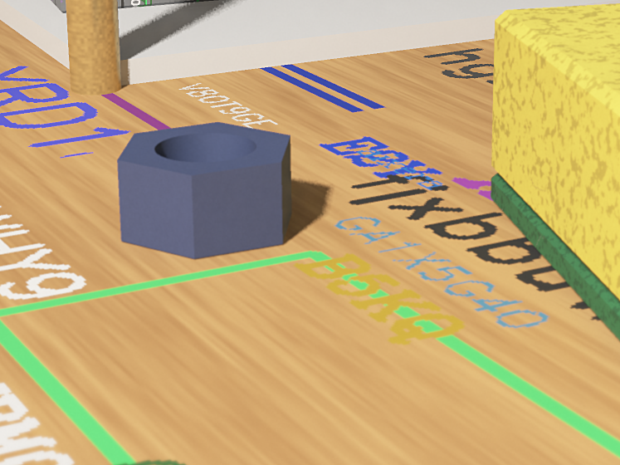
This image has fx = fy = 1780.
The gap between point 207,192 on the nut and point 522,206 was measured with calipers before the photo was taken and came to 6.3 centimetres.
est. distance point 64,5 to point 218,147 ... 17.2 centimetres
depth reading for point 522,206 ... 35.3 centimetres
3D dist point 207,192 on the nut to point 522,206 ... 6.3 centimetres
